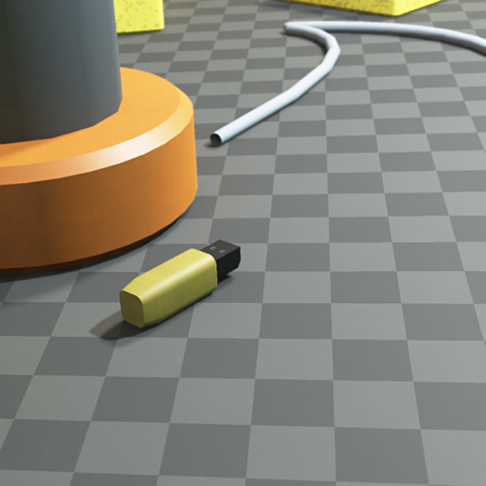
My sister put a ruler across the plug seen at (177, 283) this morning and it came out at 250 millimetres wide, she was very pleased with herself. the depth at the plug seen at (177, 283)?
Looks like 265 millimetres.
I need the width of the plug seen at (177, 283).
250 millimetres can't be right. It looks like about 13 millimetres.
